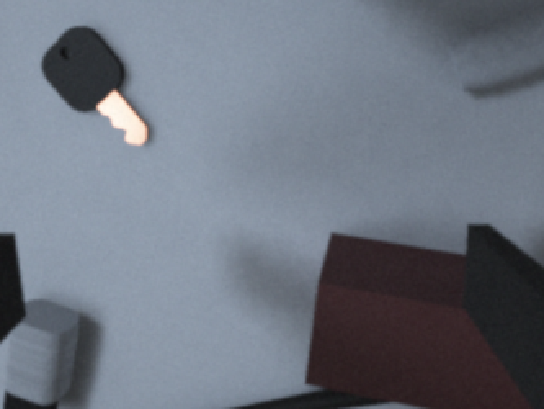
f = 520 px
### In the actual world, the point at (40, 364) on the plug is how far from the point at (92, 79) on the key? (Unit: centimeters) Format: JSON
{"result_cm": 10.1}

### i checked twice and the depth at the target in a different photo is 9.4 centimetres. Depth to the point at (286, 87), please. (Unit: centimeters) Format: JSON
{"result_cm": 15.6}

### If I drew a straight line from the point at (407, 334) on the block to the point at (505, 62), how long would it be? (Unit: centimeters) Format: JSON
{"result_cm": 7.4}

